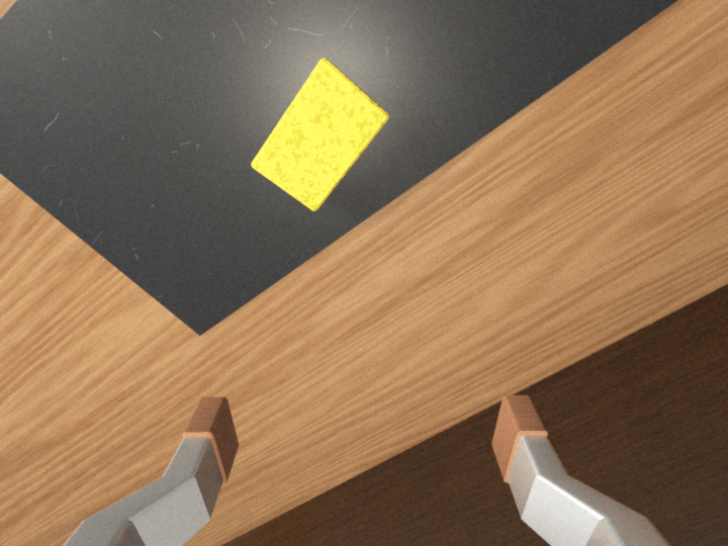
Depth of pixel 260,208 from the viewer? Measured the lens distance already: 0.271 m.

0.271 m from the camera.

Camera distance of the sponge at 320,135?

0.223 m.

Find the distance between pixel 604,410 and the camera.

Depth: 1.496 m.

